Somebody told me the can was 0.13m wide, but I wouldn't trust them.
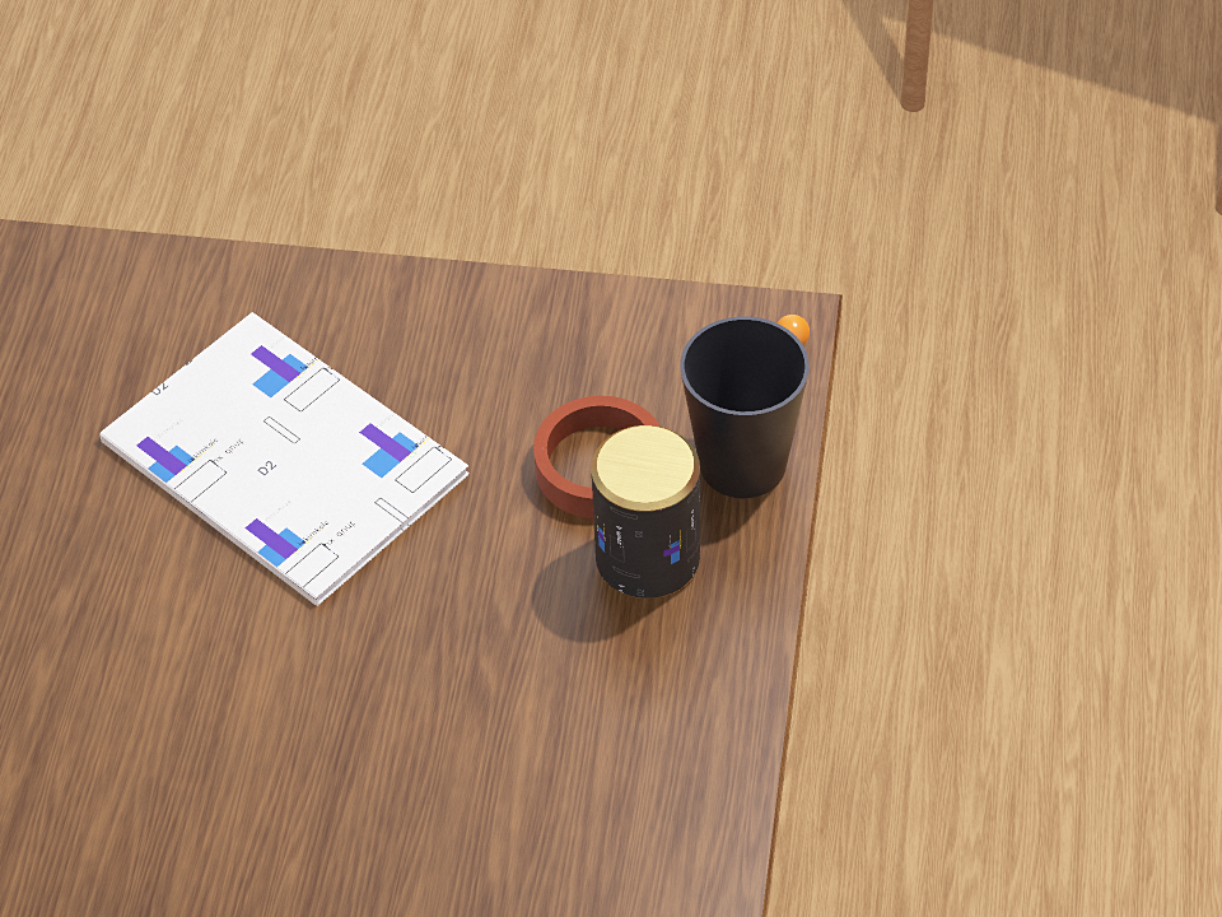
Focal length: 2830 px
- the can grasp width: 0.07m
